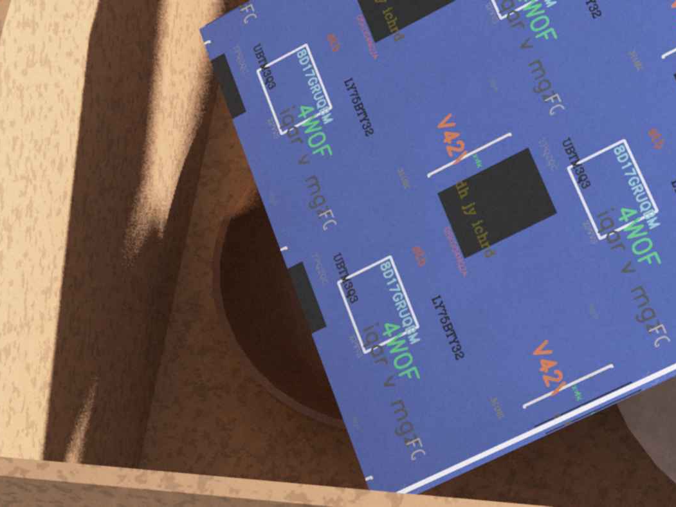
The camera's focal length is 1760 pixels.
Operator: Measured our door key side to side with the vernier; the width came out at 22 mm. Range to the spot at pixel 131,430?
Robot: ~656 mm
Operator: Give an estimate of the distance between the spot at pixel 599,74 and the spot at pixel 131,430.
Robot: ~247 mm
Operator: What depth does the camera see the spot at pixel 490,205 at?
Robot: ~503 mm
